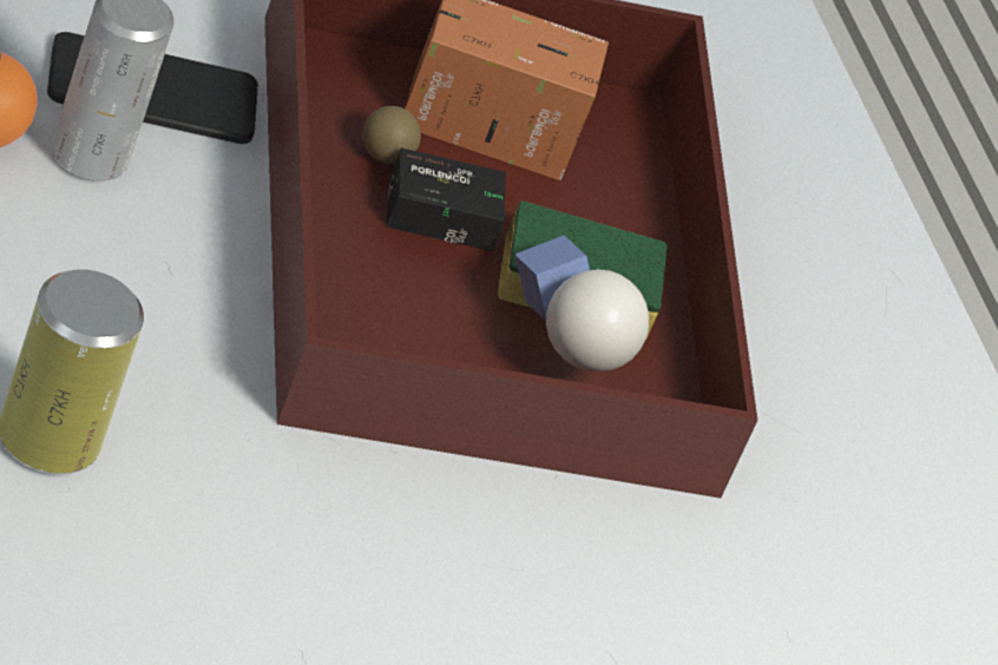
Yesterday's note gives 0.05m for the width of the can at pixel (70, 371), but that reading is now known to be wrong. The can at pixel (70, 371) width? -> about 0.06m
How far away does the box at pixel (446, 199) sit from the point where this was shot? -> about 3.08m
